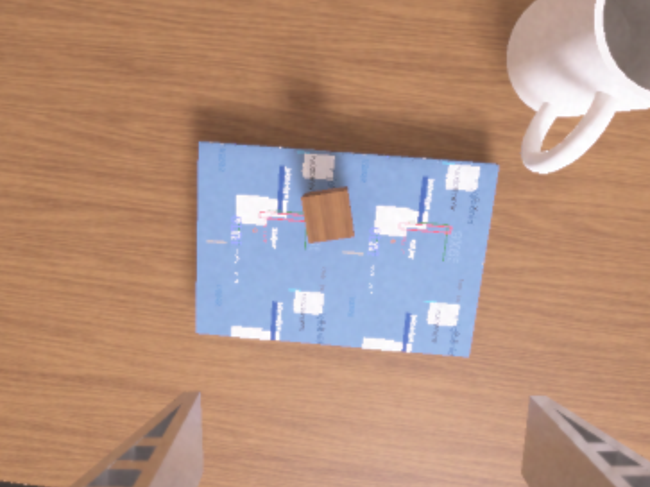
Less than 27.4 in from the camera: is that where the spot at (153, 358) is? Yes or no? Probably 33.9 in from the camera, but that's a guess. Yes.
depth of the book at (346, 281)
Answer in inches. Approximately 12.5 in.
